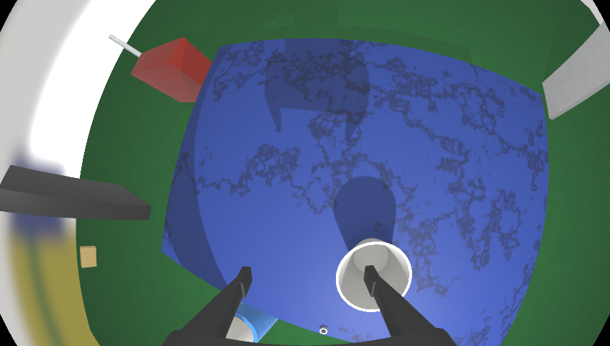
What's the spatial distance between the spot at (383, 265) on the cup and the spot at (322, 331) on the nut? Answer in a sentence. It comes to 160 mm.
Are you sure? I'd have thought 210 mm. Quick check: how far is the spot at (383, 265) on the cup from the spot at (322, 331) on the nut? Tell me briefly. About 160 mm apart.
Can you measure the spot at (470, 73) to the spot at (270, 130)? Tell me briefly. Approximately 409 mm.
